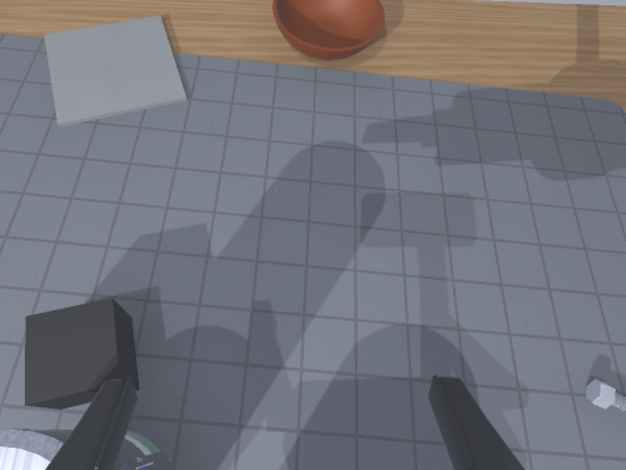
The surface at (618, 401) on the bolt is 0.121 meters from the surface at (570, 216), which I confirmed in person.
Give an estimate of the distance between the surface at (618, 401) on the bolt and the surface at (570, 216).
Measured in 3D, the distance from the surface at (618, 401) on the bolt to the surface at (570, 216) is 0.121 meters.
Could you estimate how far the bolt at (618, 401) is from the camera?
The camera is separated from the bolt at (618, 401) by 0.253 meters.
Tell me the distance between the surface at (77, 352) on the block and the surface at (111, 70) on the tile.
The vector from the surface at (77, 352) on the block to the surface at (111, 70) on the tile has a length of 0.219 meters.
